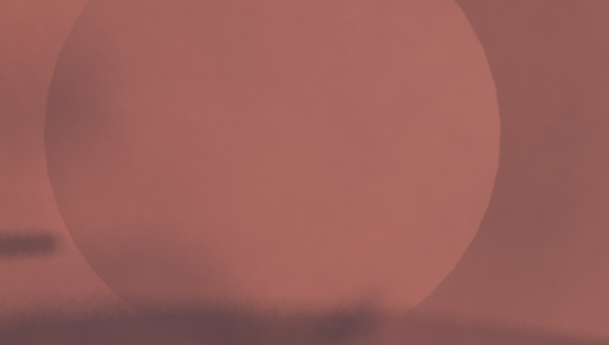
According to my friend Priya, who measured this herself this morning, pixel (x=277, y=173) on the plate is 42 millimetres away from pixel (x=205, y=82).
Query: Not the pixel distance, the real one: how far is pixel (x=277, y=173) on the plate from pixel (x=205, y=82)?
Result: 42 millimetres
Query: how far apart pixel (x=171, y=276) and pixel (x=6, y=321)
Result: Approx. 68 millimetres
